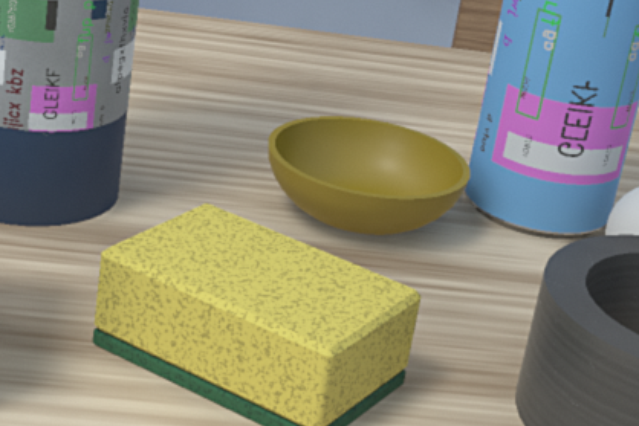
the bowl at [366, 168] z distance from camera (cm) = 67
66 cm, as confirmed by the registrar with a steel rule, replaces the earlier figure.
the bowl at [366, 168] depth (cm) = 66
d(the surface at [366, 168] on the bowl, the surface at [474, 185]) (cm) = 5
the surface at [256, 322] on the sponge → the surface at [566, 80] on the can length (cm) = 21
